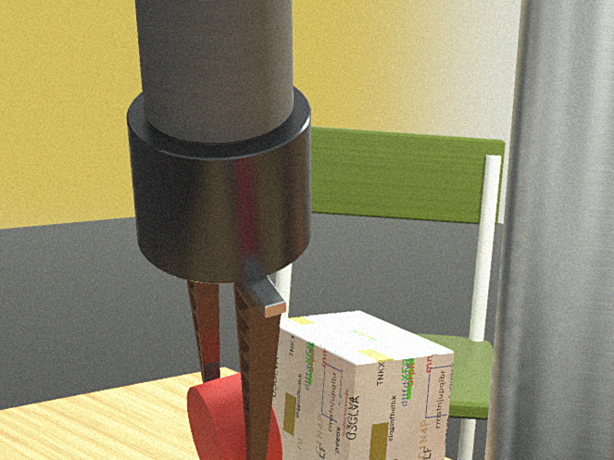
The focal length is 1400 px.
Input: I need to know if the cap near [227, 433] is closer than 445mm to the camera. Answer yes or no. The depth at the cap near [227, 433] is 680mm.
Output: no
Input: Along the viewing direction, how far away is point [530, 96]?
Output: about 336mm
